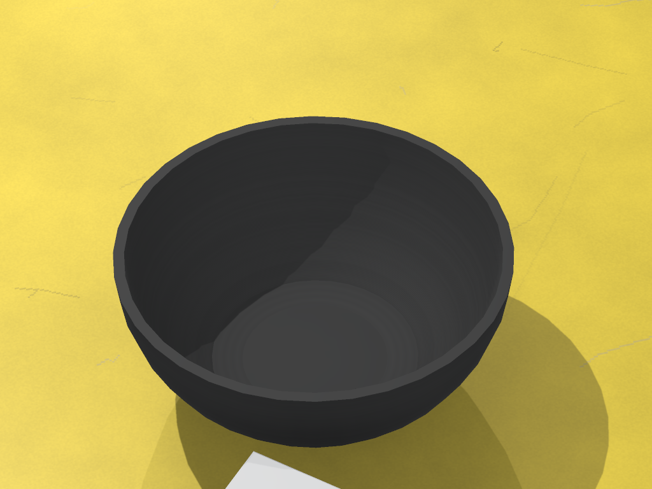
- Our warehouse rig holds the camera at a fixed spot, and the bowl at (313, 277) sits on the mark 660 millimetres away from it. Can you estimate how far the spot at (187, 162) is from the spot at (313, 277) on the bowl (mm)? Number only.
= 54
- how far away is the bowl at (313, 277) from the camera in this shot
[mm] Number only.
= 660
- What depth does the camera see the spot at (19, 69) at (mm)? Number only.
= 735
